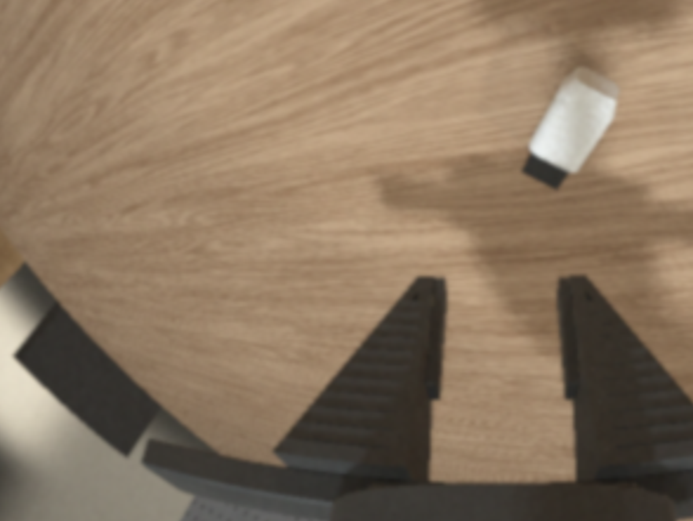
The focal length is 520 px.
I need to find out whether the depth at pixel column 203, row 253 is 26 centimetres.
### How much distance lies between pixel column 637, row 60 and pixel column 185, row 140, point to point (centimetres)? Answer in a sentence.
Measured point to point, pixel column 637, row 60 and pixel column 185, row 140 are 22.8 centimetres apart.

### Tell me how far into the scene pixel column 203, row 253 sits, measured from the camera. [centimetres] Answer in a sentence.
Measured from the camera, pixel column 203, row 253 is 35.8 centimetres away.

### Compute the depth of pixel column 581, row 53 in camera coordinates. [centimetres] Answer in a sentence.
The depth of pixel column 581, row 53 is 13.5 centimetres.

